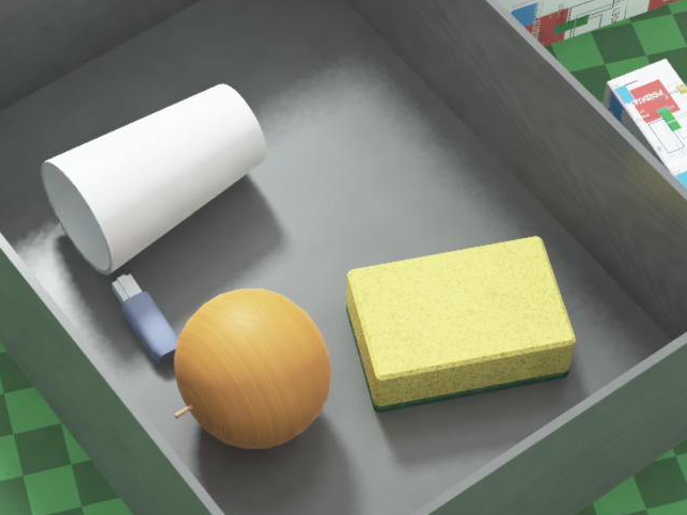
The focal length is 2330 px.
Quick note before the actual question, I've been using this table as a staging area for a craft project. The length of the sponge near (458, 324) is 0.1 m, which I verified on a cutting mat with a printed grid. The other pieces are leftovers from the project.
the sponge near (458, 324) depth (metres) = 1.1
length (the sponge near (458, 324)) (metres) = 0.1
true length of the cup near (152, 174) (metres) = 0.1
